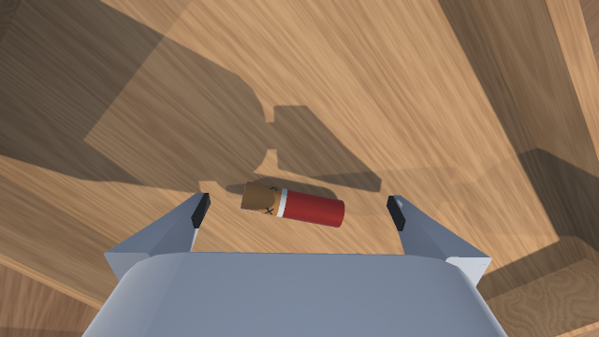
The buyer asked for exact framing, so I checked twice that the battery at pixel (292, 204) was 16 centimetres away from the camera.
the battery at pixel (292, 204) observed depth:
16 centimetres.
